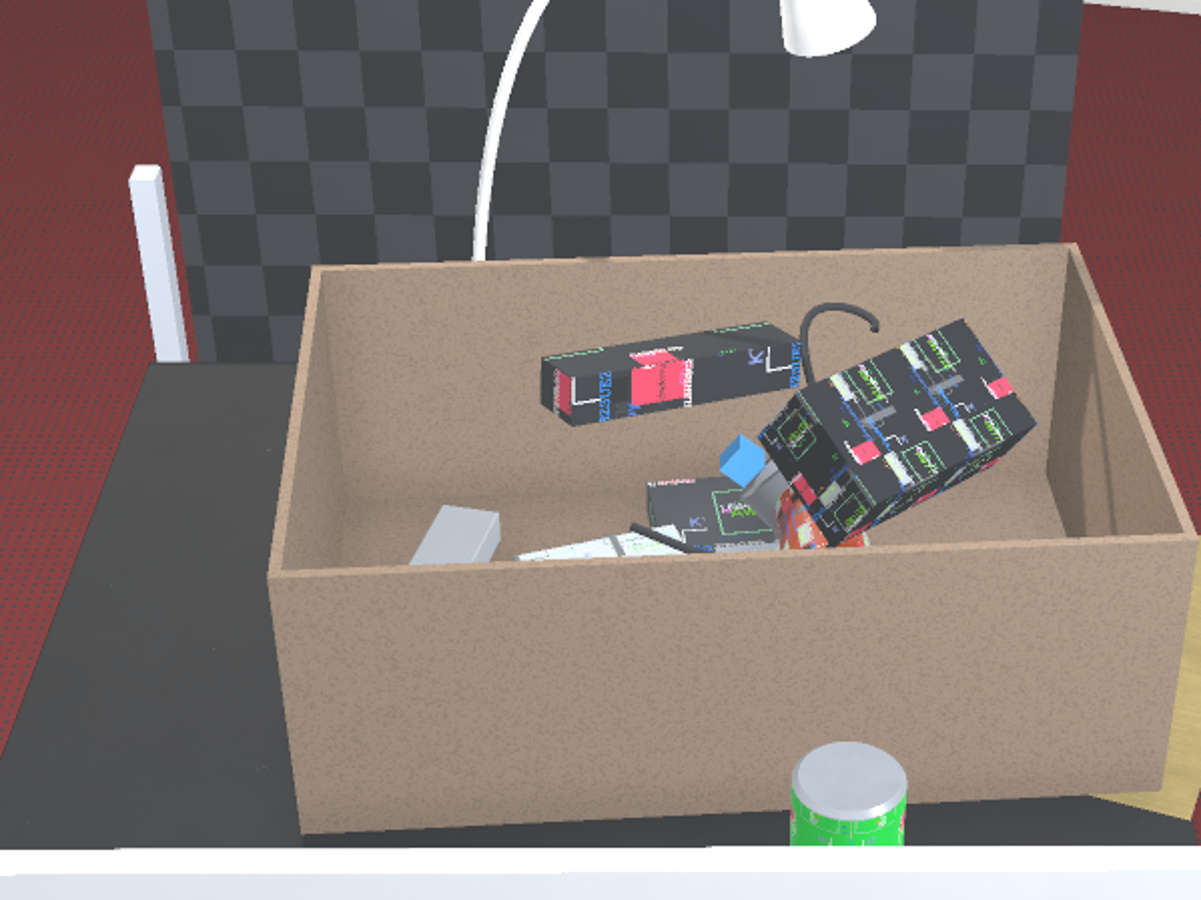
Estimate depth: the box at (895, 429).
161 cm
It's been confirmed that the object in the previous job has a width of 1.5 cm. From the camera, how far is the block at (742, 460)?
181 cm
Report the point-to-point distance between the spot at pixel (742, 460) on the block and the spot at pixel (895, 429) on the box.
23 cm
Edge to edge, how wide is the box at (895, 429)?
11 cm
